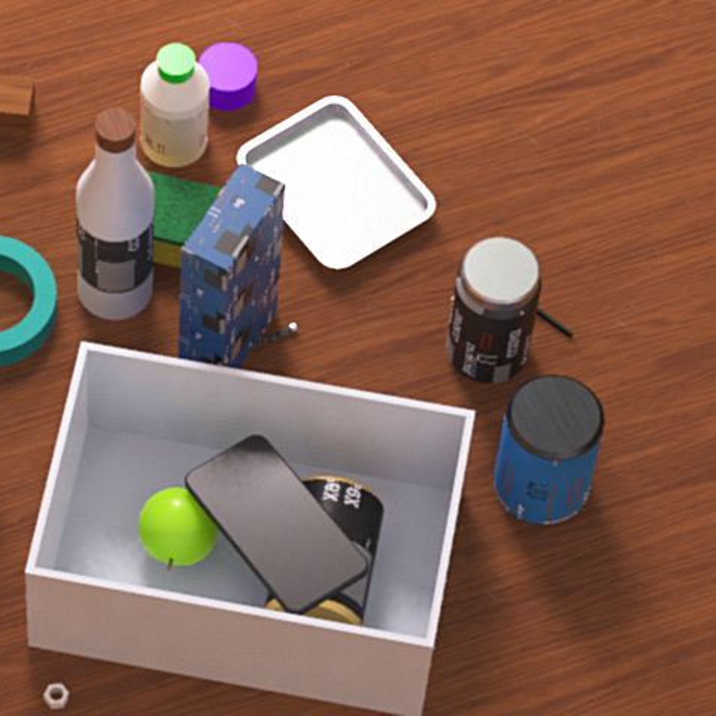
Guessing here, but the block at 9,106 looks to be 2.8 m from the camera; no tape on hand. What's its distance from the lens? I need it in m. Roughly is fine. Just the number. 3
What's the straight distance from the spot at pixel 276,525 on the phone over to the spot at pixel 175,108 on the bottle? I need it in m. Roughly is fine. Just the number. 0.4
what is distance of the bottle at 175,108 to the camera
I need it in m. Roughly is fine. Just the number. 2.9
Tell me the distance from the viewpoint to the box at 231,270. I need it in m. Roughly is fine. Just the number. 2.7
